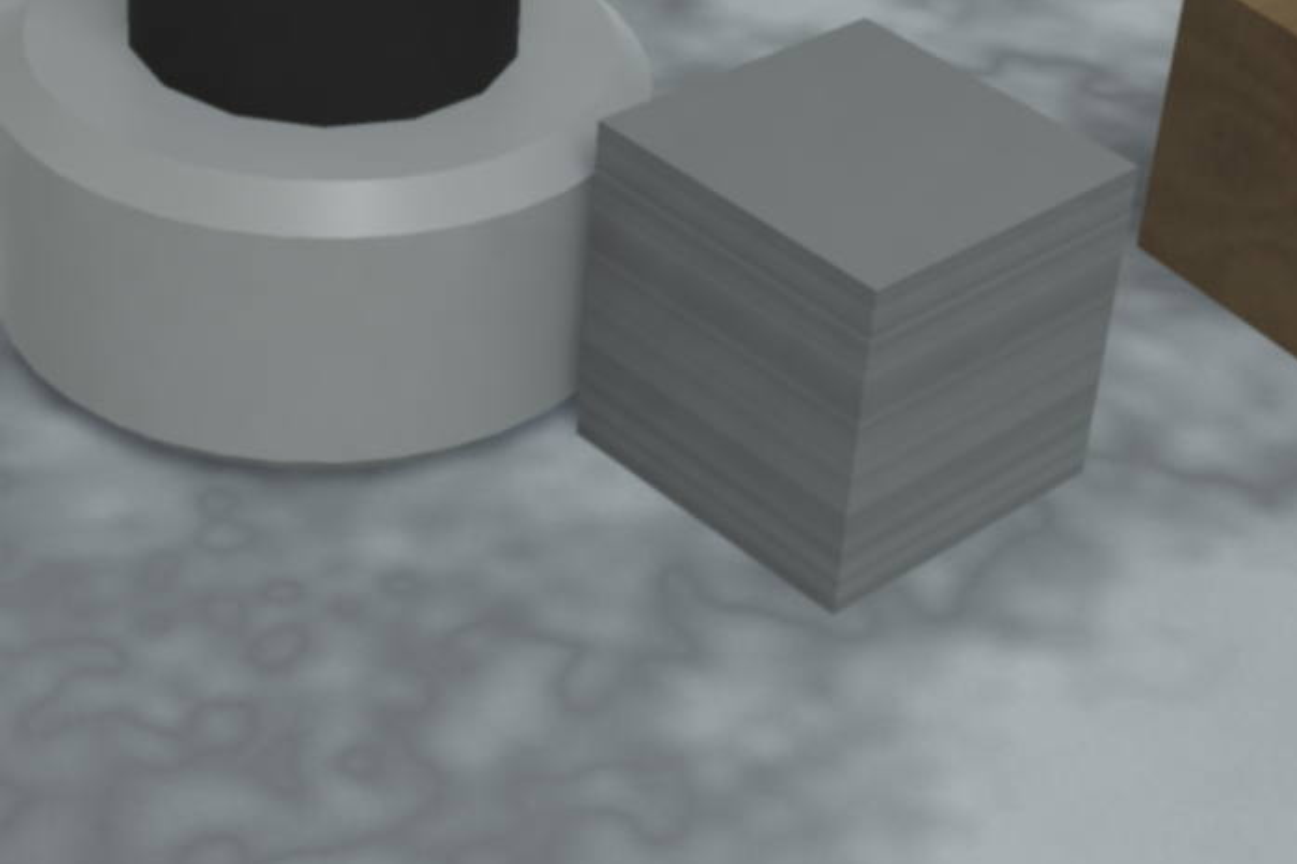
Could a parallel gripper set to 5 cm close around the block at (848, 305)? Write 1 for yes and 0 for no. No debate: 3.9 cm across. 1
